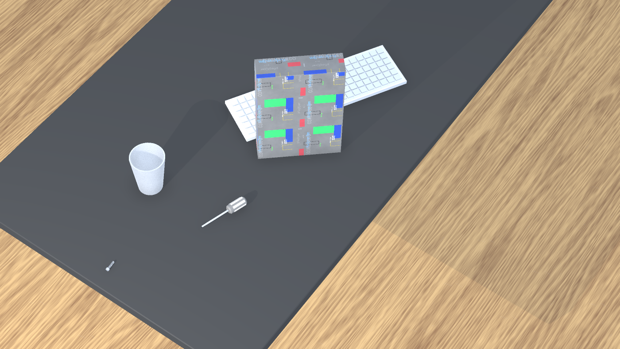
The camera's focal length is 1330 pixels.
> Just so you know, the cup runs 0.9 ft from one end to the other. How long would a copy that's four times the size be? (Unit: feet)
3.6 ft
